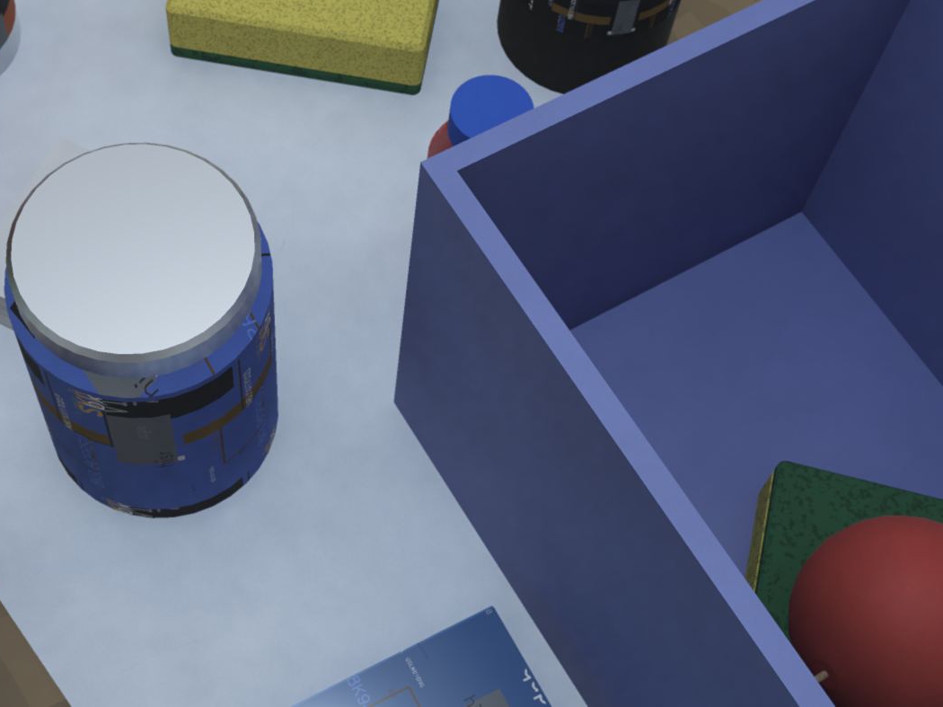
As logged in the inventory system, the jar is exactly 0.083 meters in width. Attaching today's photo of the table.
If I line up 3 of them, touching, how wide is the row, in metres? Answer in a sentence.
That comes to 0.249 meters.
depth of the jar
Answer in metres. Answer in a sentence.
The camera is 0.496 meters from the jar.
